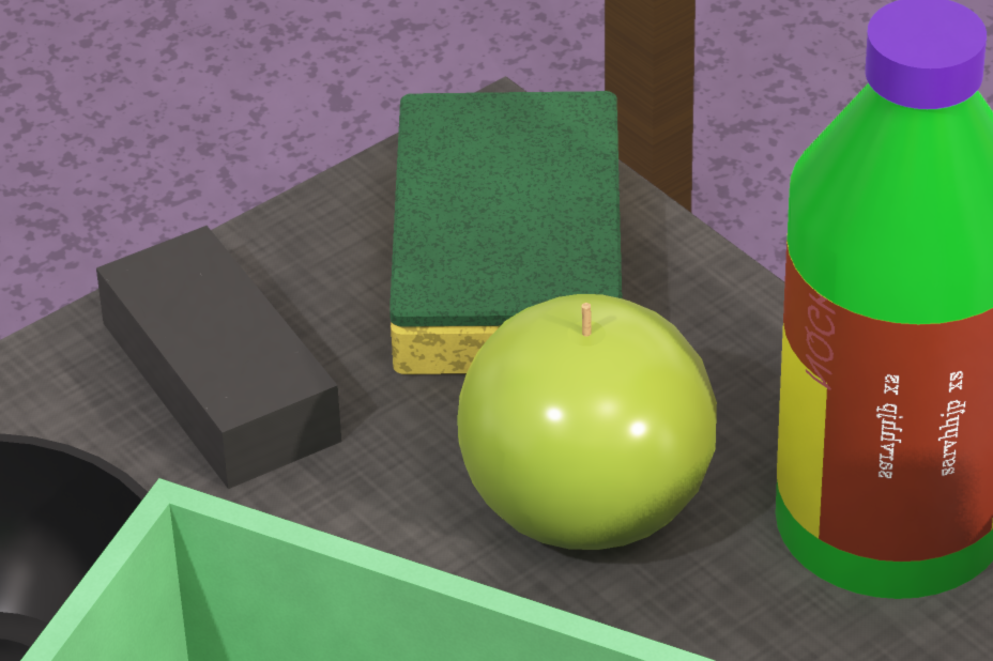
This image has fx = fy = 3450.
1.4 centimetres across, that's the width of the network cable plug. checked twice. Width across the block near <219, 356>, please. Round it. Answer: 4 centimetres
